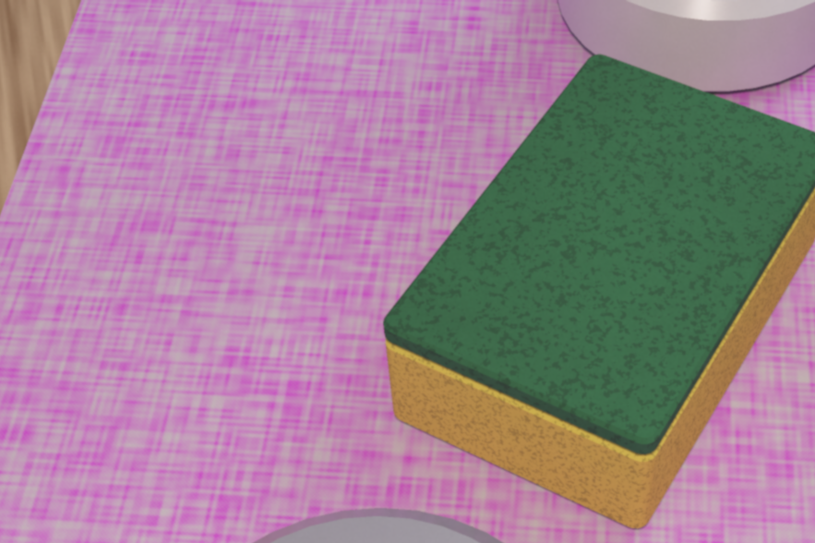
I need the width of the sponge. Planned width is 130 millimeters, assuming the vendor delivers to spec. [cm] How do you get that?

Depth ≈ 39.4 cm
Opposite edges: (478, 198), (746, 356)
Apparent span = √((746 − 478)² + (356 − 198)²) = 311 px
Focal length ≈ 1560 px
True span = depth × apparent span ÷ focal length = 39.4 × 311 ÷ 1560 = 7.9 cm
